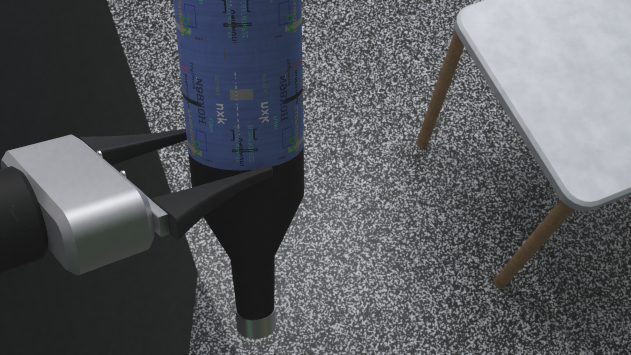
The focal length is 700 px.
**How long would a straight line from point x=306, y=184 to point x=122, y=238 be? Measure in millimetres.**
It comes to 1267 millimeters.

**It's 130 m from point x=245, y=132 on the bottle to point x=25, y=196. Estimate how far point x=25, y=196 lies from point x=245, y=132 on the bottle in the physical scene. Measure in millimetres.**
I think there's been a mix-up: it looks like 127 millimeters, not 130 m.

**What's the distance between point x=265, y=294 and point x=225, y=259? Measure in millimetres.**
Looks like 1050 millimeters.

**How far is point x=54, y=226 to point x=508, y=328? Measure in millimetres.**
That's roughly 1297 millimeters.

